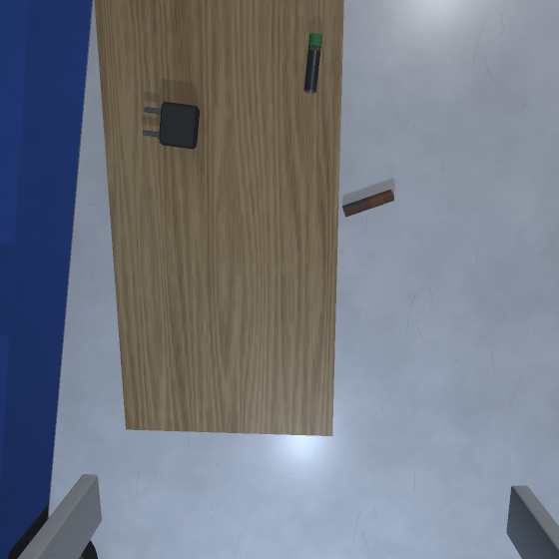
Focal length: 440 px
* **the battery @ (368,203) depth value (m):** 0.38
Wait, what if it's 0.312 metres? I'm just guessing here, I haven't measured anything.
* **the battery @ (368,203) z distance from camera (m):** 0.38
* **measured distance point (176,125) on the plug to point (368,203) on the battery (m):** 0.176
